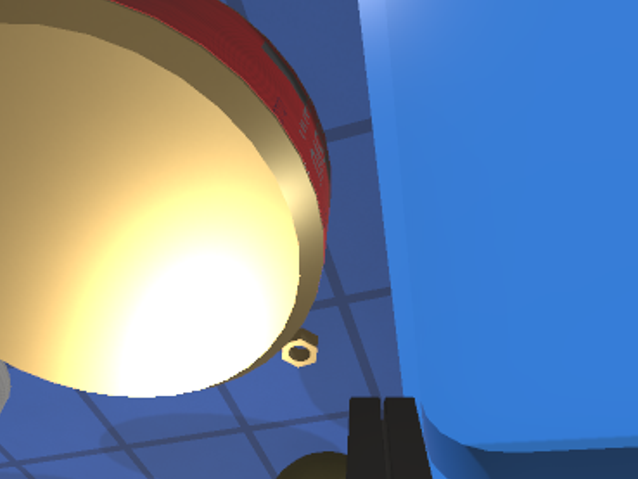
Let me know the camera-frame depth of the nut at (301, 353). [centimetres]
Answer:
15.3 cm.
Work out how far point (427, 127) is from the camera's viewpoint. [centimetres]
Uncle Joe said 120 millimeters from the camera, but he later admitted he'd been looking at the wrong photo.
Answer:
11.3 cm.
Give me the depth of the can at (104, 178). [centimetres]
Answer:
8.8 cm.
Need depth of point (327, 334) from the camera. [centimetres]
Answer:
15.1 cm.
